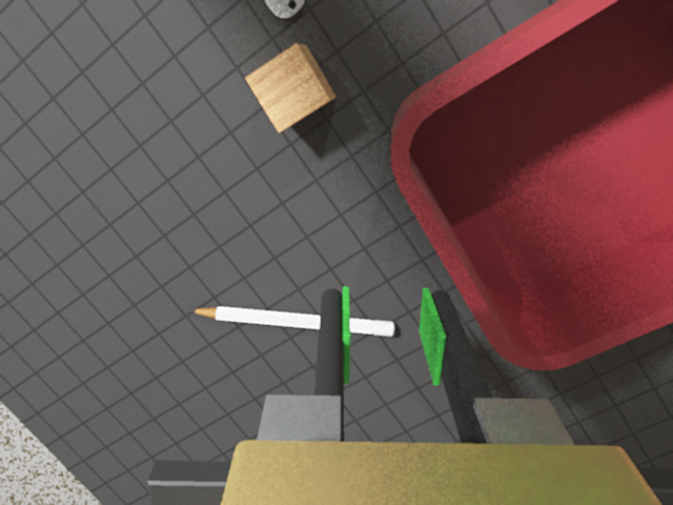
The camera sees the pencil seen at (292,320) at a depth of 11in.
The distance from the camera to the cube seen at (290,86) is 9in.
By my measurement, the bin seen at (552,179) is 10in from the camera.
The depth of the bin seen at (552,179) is 10in.
